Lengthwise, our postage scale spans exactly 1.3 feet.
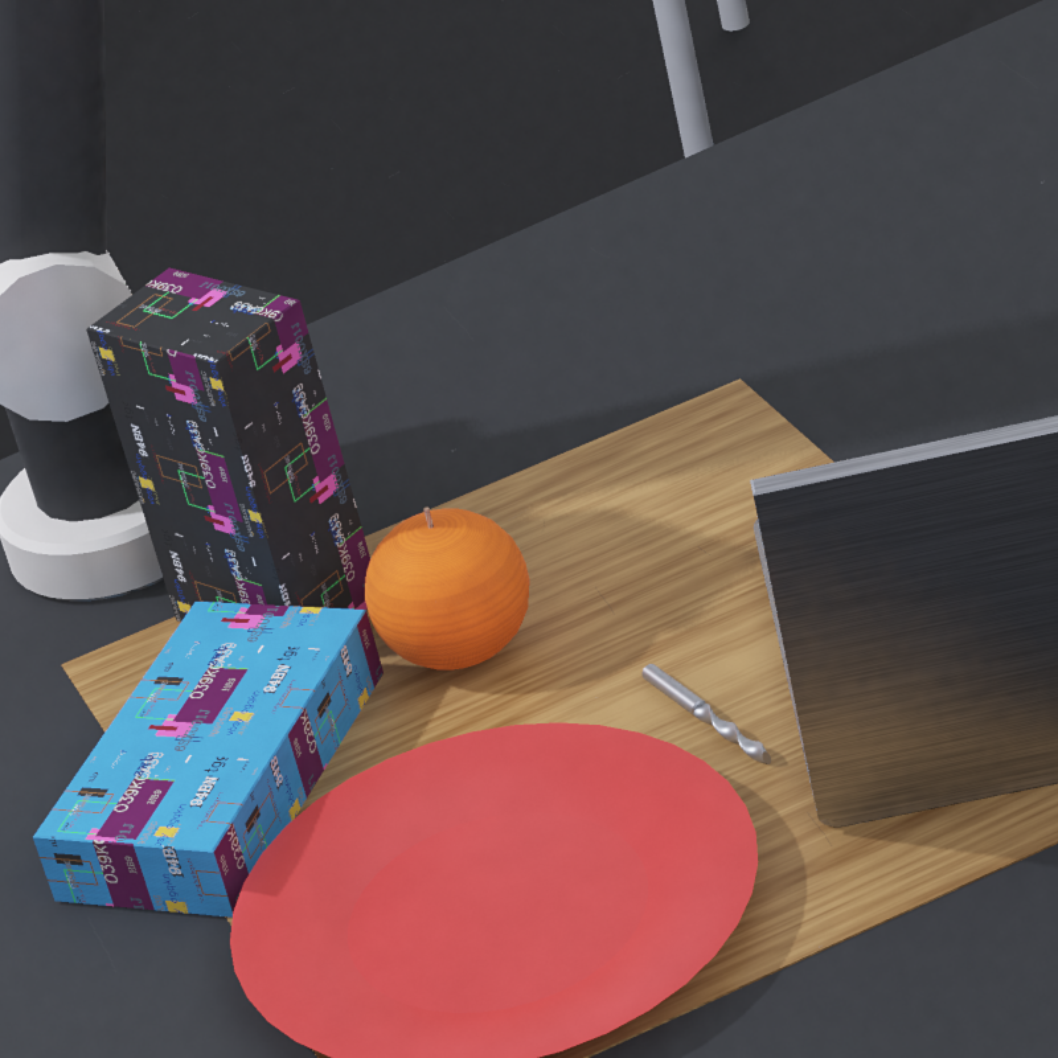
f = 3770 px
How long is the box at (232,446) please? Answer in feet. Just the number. 0.5
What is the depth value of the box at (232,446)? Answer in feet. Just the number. 5.6
